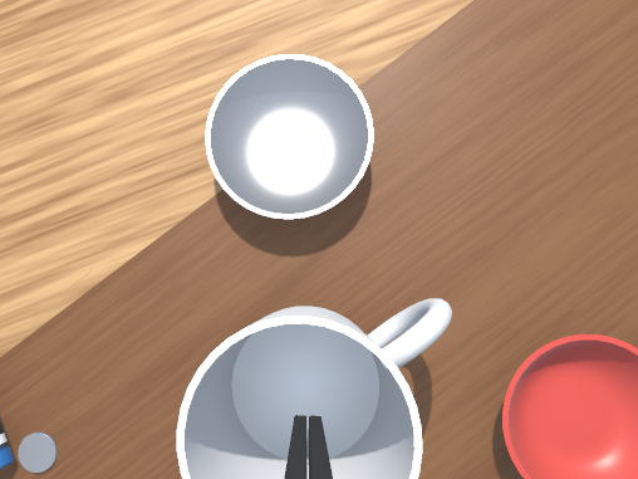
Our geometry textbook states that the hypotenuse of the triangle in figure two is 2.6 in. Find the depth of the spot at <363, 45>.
11.8 in
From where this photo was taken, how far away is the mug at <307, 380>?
10.8 in
